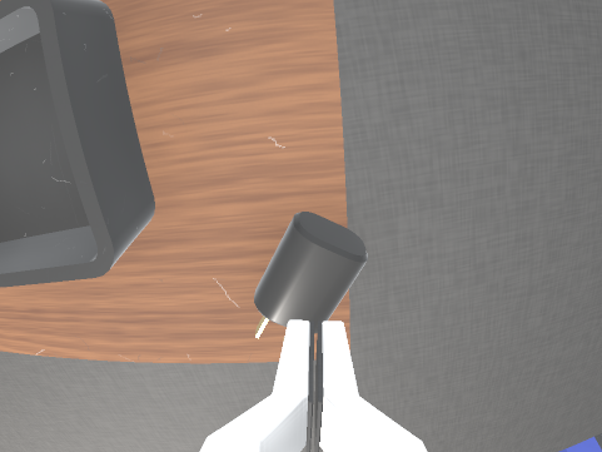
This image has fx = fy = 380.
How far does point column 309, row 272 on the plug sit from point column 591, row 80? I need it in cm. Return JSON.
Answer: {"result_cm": 14.2}
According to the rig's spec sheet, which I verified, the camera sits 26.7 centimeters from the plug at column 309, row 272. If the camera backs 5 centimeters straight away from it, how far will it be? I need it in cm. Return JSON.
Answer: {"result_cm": 31.7}
